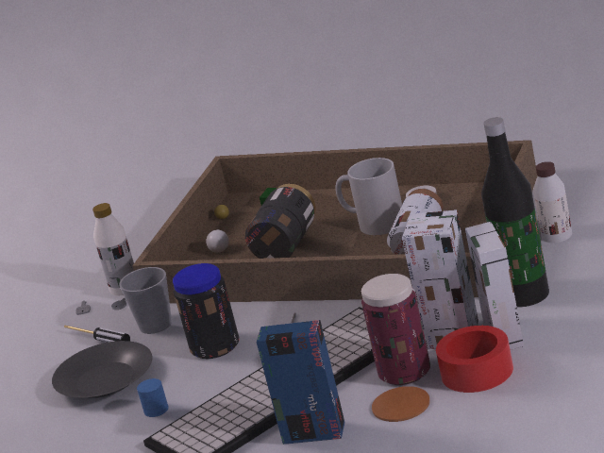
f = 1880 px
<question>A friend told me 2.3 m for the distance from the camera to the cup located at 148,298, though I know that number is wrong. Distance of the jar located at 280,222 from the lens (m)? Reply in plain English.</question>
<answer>It's 3.16 m away.</answer>
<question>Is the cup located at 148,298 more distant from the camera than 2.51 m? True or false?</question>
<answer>true</answer>
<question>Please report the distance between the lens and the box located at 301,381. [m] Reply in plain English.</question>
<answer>The box located at 301,381 sits about 2.65 m away.</answer>
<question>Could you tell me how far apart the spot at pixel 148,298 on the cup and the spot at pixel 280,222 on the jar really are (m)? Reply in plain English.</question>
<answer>The distance is about 0.27 m.</answer>
